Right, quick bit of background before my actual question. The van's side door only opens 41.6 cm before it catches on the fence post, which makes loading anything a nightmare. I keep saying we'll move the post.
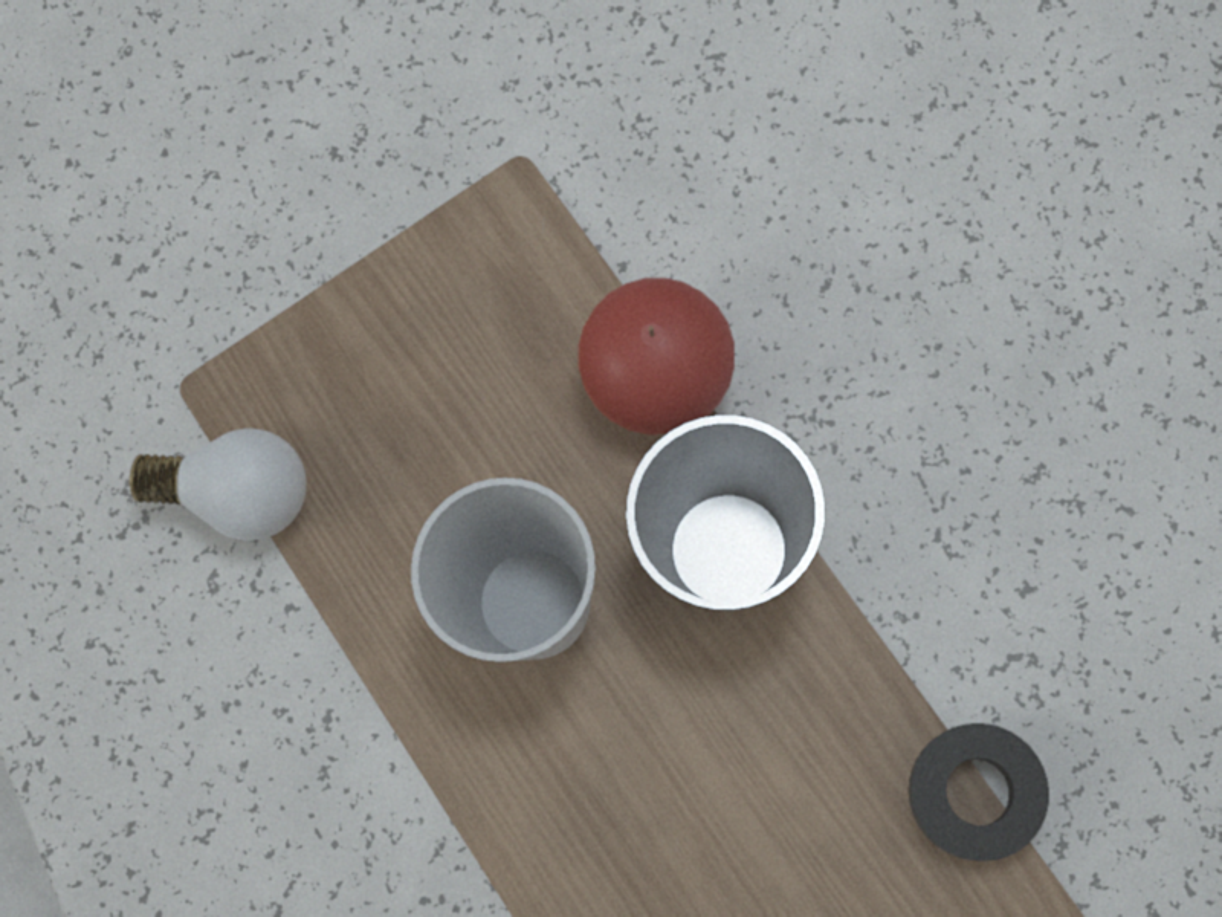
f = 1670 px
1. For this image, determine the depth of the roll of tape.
79.9 cm
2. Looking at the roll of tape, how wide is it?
6.6 cm
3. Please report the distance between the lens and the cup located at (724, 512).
85.5 cm
